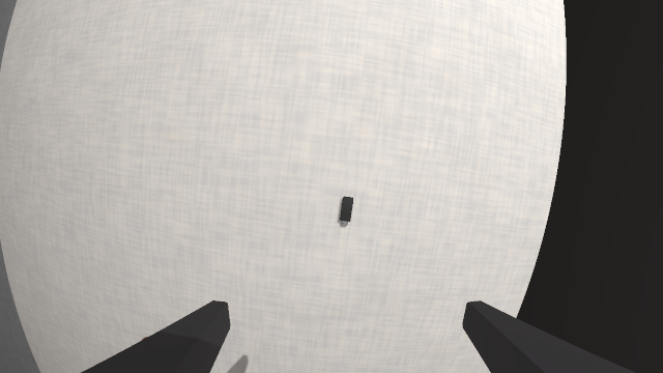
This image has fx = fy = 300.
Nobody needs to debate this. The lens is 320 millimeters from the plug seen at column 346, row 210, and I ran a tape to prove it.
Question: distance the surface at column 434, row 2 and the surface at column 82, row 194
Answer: 521 millimeters.

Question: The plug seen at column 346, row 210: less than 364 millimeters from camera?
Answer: Yes.

